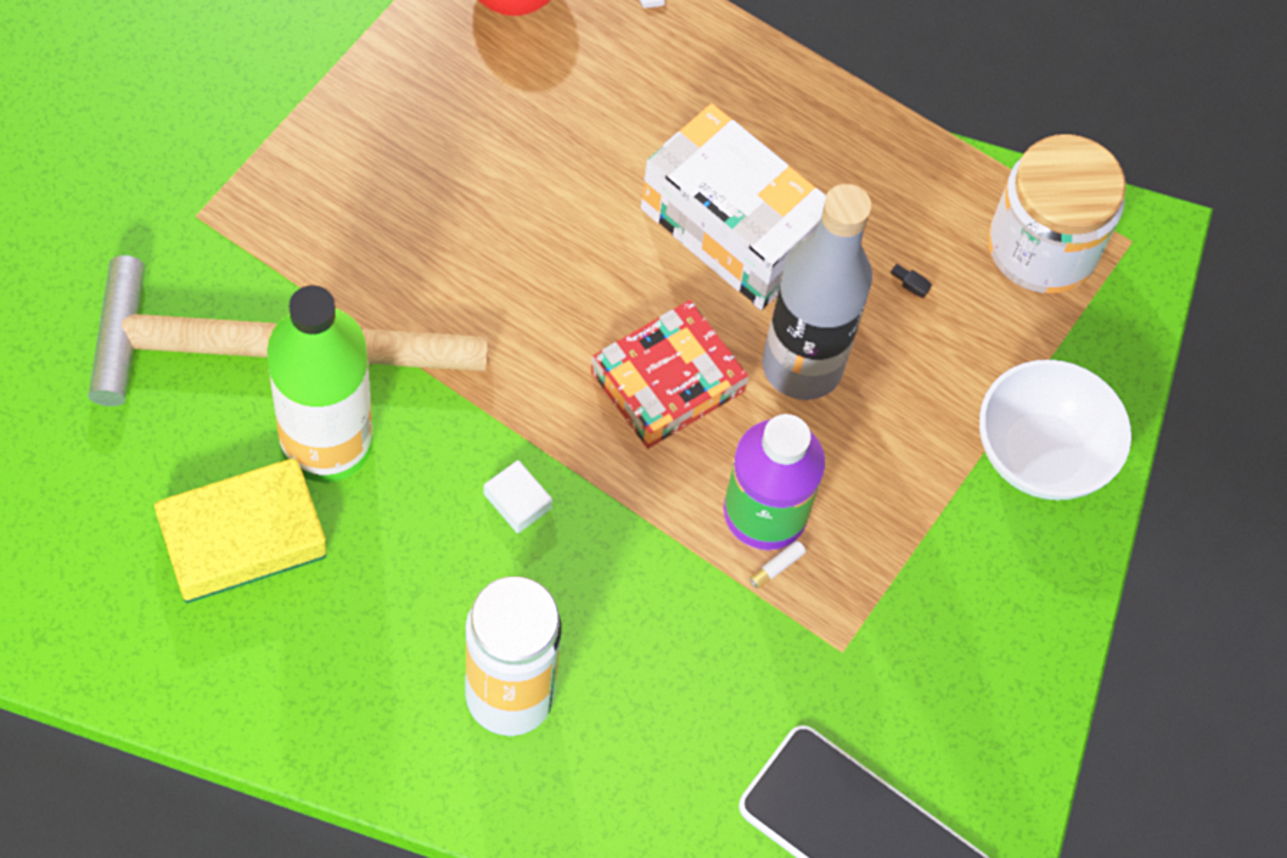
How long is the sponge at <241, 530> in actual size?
Roughly 0.1 m at its longest.
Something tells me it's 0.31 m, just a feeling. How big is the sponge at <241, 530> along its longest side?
Maybe 0.1 m.
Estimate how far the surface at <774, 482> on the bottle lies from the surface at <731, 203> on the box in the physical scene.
About 0.23 m.
